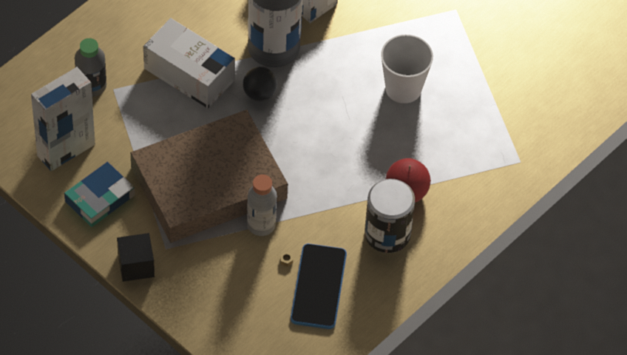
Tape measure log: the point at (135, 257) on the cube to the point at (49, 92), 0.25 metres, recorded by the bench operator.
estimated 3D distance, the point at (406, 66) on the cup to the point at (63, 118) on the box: 0.51 metres
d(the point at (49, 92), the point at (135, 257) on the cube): 0.25 metres
